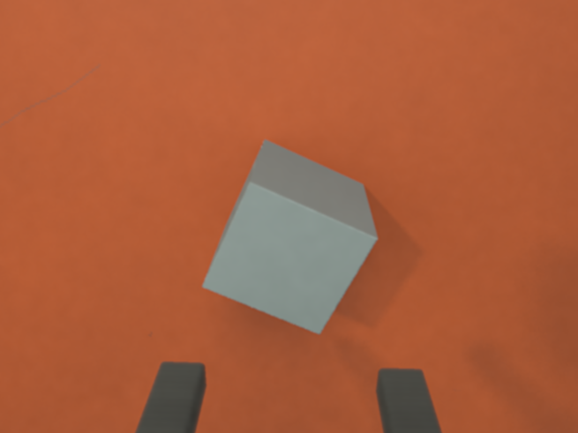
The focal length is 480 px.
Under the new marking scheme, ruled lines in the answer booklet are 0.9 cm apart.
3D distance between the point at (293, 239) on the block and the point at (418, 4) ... 9.3 cm
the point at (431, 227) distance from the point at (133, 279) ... 13.3 cm
